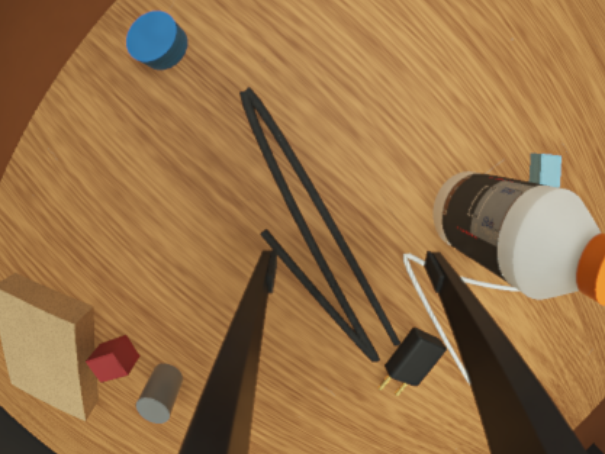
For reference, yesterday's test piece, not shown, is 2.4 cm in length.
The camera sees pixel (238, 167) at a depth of 22 cm.
